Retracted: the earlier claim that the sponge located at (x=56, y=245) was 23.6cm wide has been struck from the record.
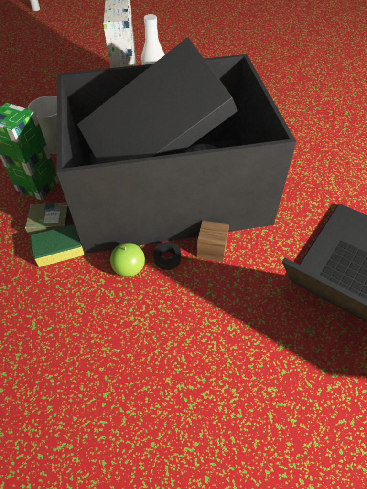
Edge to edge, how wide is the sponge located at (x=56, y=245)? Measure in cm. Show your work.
Distance ~ 77.4 cm
Endpoints: (32, 251), (79, 239)
Apparent size = sqrt((79 - 32)**2 + (251 - 239)**2) = 49 px
Focal length ~ 400 px
Actual size = distance * apparent size / focal length = 77.4 * 49 / 400 = 9.5 cm
